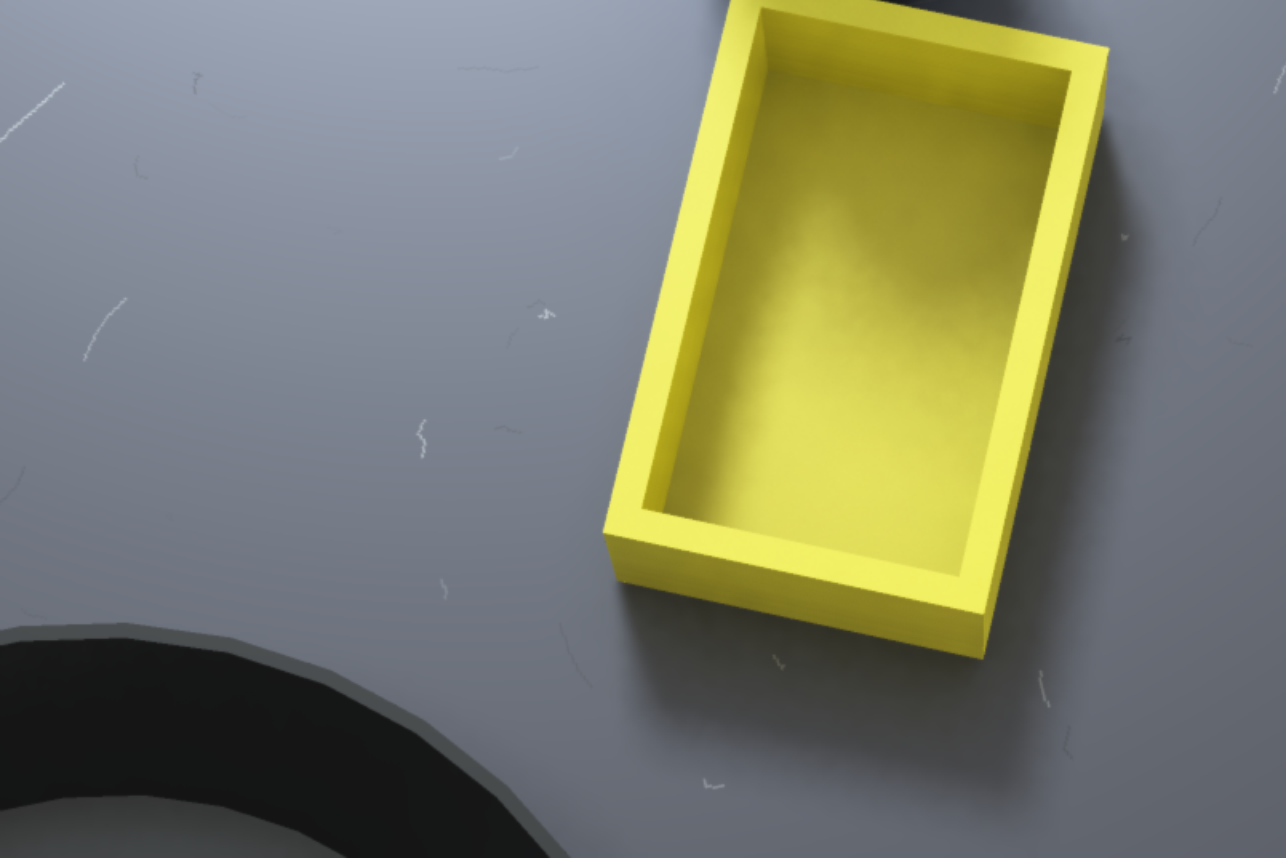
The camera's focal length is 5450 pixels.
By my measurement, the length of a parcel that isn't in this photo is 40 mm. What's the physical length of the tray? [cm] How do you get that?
Distance from the camera: about 109.8 cm
Opposite edges: (788, 616), (922, 10)
Size in pixels = sqrt((922 - 788)^2 + (616 - 10)^2) = 621 px
True size = distance from the camera * size in pixels / focal length = 109.8 * 621 / 5450 = 12.5 cm
